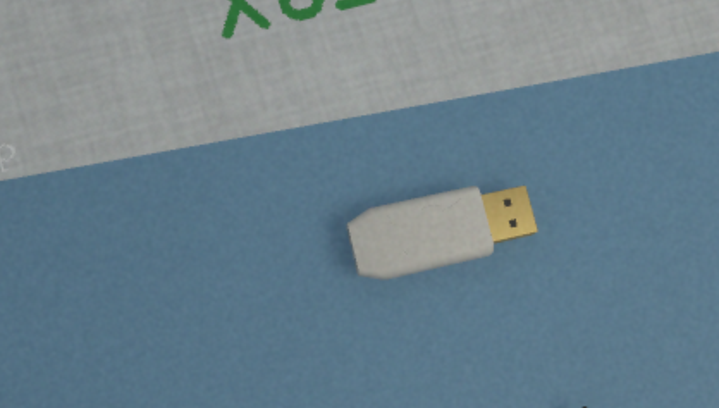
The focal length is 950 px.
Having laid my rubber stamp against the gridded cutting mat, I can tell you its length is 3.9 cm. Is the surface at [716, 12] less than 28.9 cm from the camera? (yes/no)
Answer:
Yes
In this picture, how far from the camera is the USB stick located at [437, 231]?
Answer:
~22.5 cm
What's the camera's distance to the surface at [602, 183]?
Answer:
~23.8 cm
